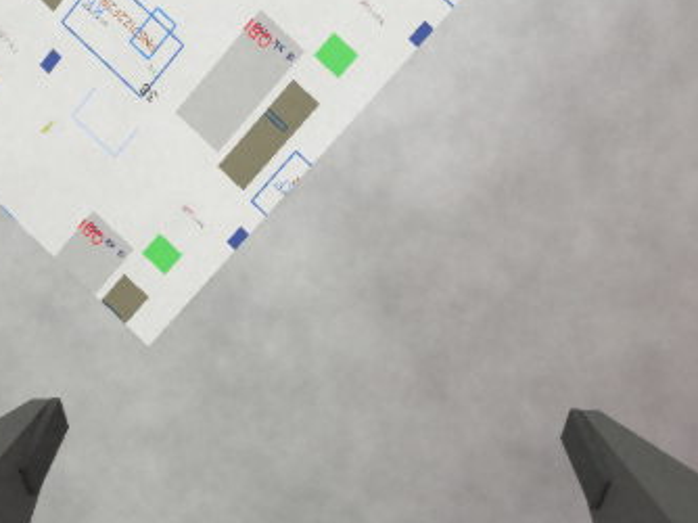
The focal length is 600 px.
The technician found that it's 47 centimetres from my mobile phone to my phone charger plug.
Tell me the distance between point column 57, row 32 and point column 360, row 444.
A string stretched from point column 57, row 32 to point column 360, row 444 would measure 27.9 centimetres.
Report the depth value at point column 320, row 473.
Along the camera's viewing axis, point column 320, row 473 is 33.5 centimetres out.
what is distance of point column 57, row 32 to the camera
The camera sees point column 57, row 32 at a depth of 32.3 centimetres.
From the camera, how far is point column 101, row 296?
The range from the camera to point column 101, row 296 is 33.2 centimetres.
